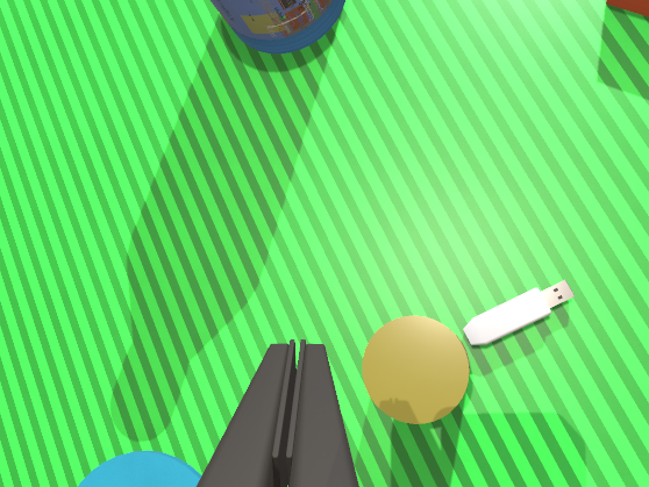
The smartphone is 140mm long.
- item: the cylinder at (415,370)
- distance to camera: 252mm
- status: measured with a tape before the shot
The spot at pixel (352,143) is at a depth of 326mm.
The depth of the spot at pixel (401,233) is 311mm.
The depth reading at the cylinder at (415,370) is 252mm.
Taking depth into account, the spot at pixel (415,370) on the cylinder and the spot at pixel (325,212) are 109mm apart.
